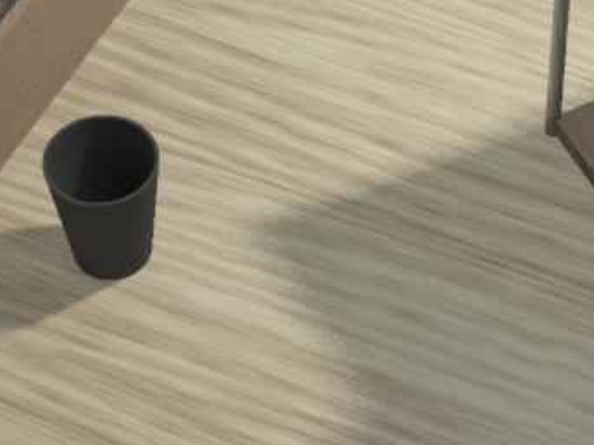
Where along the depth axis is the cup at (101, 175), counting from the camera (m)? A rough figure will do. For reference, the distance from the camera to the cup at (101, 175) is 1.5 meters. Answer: 1.5 meters.
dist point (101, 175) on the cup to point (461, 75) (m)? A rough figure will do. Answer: 0.2 meters.
